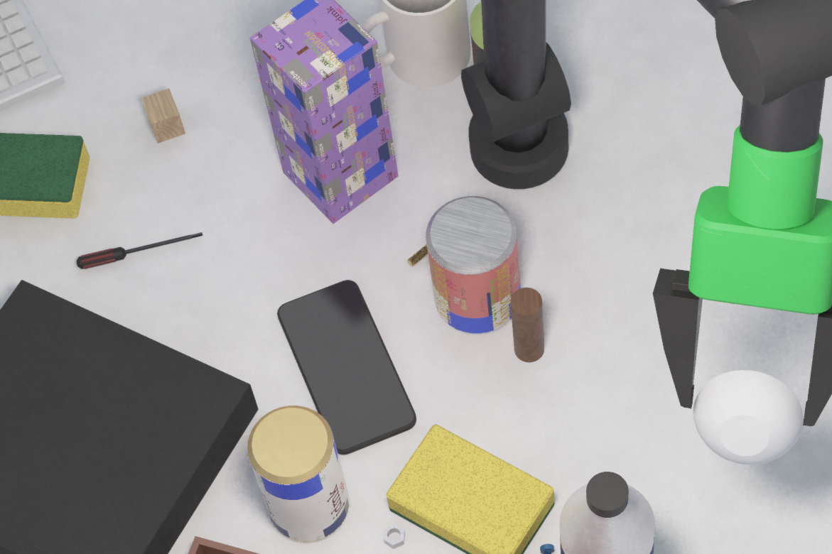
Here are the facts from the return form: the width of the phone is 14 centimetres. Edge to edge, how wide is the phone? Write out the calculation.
Actual size = 14.0 cm (from the question)
So the width is 14.0 cm.
